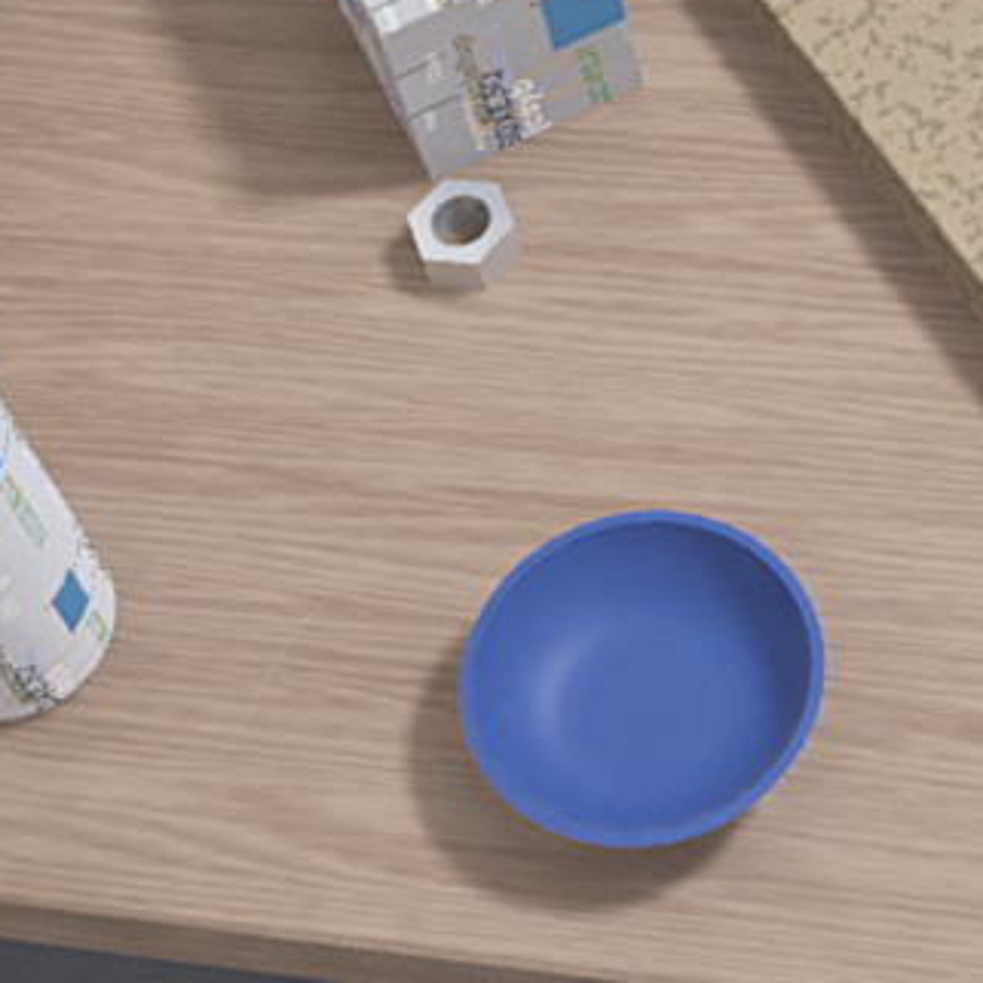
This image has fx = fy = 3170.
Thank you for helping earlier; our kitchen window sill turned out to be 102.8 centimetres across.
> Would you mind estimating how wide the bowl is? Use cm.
8.6
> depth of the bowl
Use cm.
77.1
